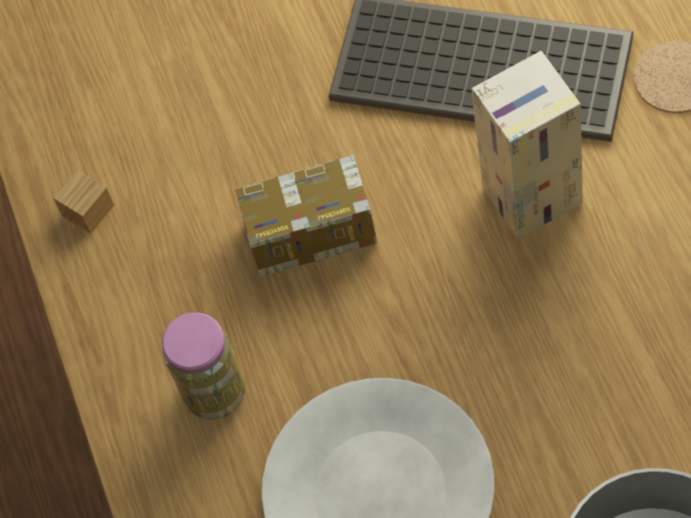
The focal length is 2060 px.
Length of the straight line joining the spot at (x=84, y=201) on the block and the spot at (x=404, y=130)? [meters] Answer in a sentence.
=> Measured point to point, the spot at (x=84, y=201) on the block and the spot at (x=404, y=130) are 0.34 metres apart.
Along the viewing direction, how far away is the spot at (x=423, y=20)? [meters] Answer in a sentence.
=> The camera sees the spot at (x=423, y=20) at a depth of 2.19 metres.
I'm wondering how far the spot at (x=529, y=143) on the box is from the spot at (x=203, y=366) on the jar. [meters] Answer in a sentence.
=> Going straight from the spot at (x=203, y=366) on the jar to the spot at (x=529, y=143) on the box covers 0.37 metres.
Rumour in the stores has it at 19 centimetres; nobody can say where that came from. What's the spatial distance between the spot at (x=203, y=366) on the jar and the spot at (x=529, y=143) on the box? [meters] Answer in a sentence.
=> Going straight from the spot at (x=203, y=366) on the jar to the spot at (x=529, y=143) on the box covers 0.37 metres.
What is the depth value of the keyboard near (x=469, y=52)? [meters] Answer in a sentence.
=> Measured from the camera, the keyboard near (x=469, y=52) is 2.17 metres away.
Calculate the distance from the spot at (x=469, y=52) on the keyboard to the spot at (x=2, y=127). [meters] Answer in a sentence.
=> The 3D distance between the spot at (x=469, y=52) on the keyboard and the spot at (x=2, y=127) comes to 0.51 metres.
